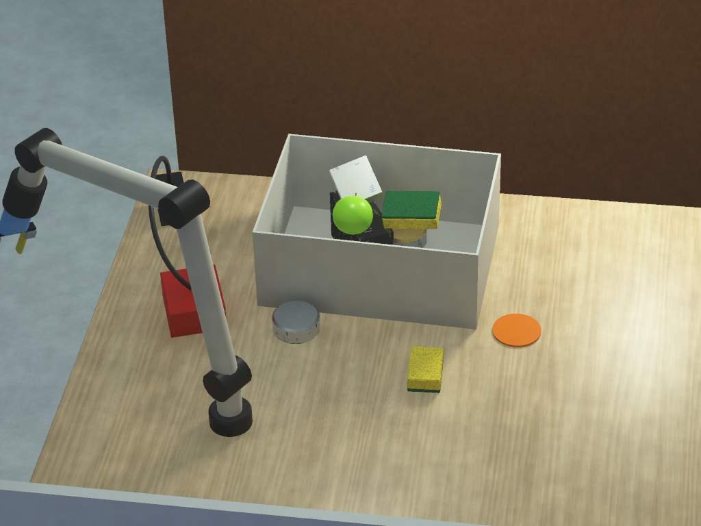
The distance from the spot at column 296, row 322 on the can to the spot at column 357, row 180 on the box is 0.3 meters.
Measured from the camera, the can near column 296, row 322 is 3.53 meters away.
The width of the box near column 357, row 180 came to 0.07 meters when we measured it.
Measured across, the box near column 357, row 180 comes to 0.07 meters.
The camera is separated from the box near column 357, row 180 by 3.52 meters.
